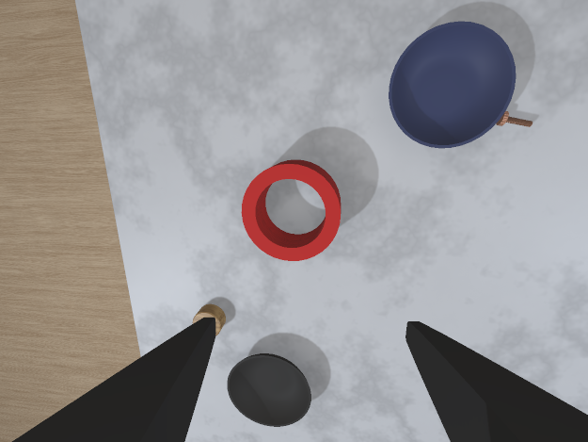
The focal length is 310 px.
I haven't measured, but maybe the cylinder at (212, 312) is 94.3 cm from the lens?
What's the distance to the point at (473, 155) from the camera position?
33.7 cm
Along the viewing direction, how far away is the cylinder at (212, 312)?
42 cm
